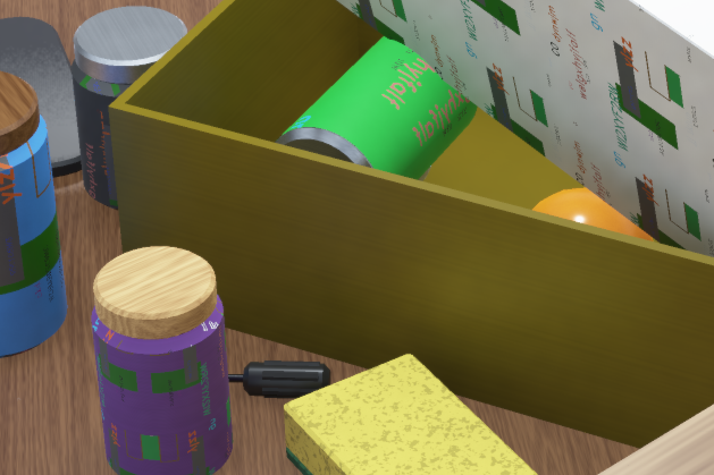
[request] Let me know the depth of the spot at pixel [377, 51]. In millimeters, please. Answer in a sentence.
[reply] The z-distance from the camera to the spot at pixel [377, 51] is 1403 millimetres.
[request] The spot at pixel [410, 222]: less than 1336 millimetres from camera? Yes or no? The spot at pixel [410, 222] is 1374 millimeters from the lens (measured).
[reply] No.
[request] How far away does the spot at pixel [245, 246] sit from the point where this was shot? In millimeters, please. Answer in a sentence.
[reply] The scene depth at the spot at pixel [245, 246] is 1439 millimetres.
